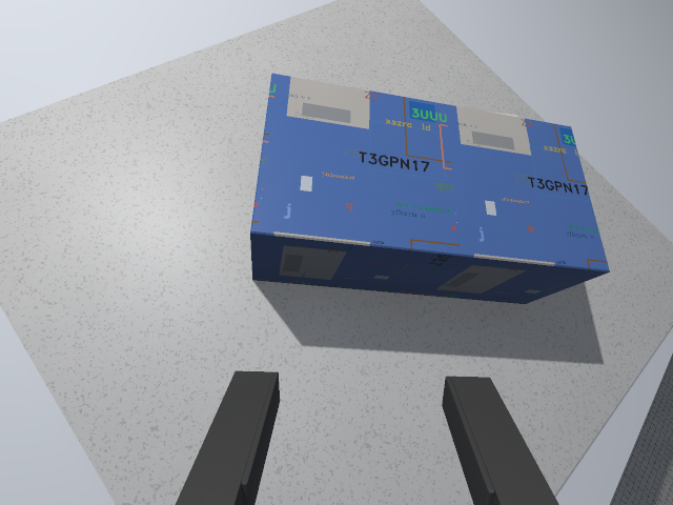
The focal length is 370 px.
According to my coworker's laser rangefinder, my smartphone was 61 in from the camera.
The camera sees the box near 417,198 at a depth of 8.4 in.
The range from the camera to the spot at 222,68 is 12.6 in.
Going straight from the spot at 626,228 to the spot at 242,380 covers 14.9 in.
